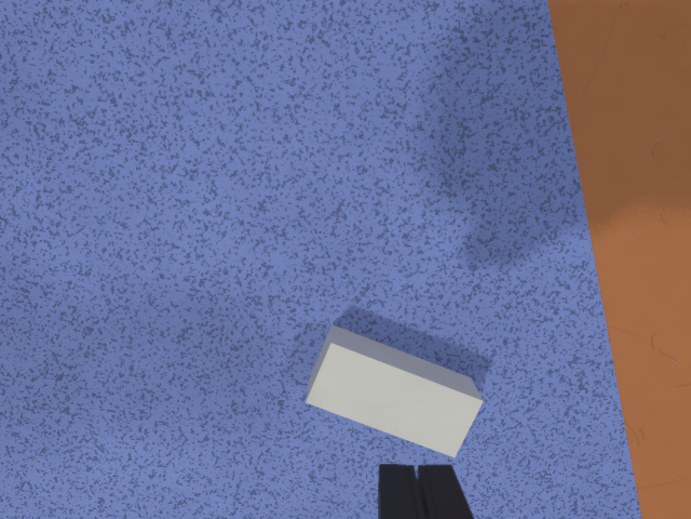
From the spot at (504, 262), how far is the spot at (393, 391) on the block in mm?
77 mm

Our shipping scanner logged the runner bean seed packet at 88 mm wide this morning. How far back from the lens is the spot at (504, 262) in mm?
247 mm

